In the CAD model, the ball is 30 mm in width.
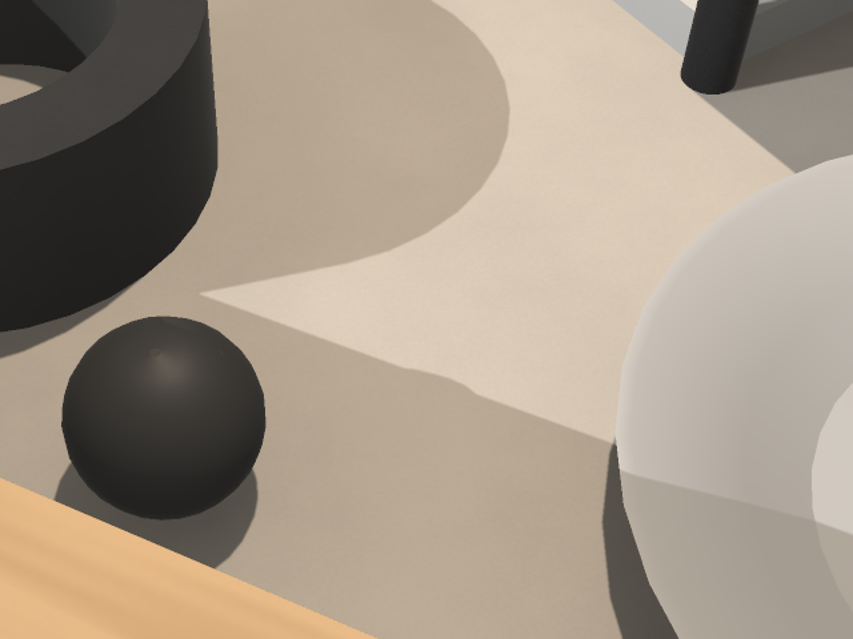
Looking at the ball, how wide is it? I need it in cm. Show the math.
True size: about 3.0 cm (from the question)
Answer: 3.0 cm
